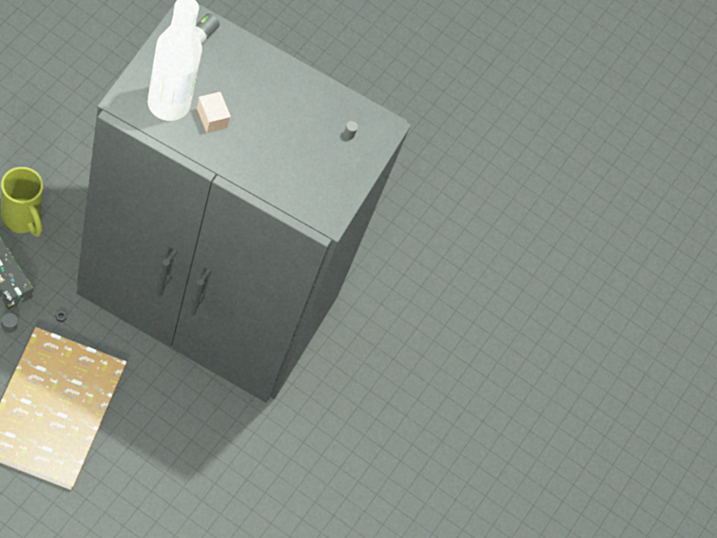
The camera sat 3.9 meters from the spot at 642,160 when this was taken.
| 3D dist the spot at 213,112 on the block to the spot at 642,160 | 1.3 meters. |
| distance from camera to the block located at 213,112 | 2.9 meters. |
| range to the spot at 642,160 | 3.9 meters. |
